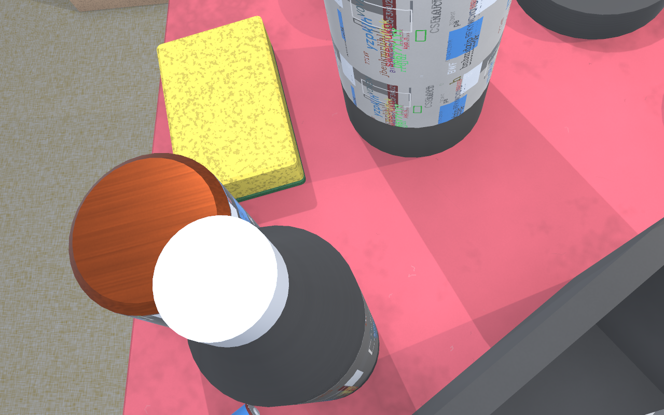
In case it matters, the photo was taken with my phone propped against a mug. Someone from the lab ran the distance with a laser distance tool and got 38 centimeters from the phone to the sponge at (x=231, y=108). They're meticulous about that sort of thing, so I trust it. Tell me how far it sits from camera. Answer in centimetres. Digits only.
38
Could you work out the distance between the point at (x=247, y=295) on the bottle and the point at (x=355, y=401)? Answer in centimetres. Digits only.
22.6
